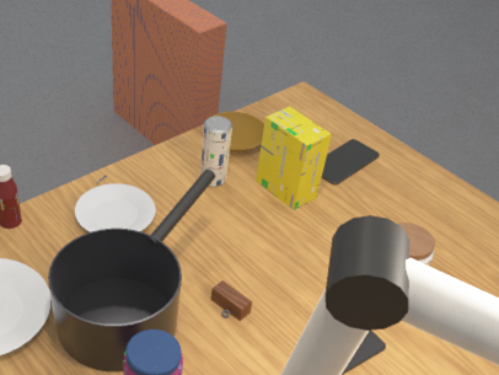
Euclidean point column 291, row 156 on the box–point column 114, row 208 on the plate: 1.1 feet
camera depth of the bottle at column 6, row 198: 4.1 feet
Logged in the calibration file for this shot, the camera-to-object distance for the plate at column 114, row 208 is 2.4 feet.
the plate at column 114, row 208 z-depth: 2.4 feet
